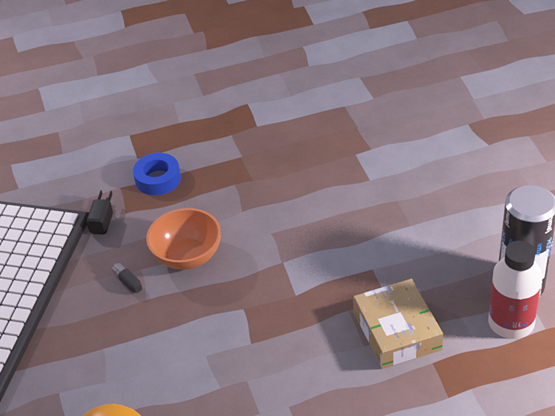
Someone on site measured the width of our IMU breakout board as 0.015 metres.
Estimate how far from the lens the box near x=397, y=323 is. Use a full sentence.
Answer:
Relative to the camera, the box near x=397, y=323 sits at a depth of 1.167 metres.
